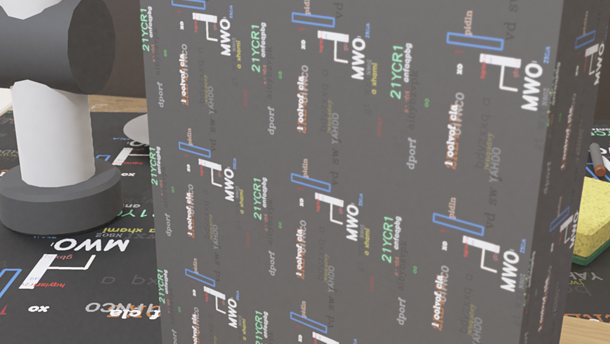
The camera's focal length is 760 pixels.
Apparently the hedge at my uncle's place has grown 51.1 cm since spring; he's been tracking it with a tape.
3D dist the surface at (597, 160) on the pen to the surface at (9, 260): 53.8 cm
